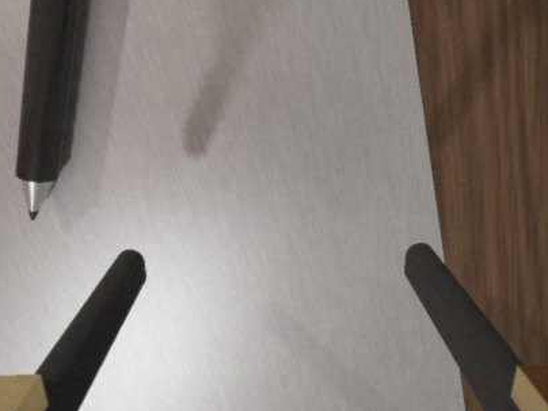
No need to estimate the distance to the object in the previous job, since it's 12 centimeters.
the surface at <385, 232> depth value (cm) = 16
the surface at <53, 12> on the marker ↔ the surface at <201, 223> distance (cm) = 9
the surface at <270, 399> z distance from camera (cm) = 20
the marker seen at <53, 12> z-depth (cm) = 12
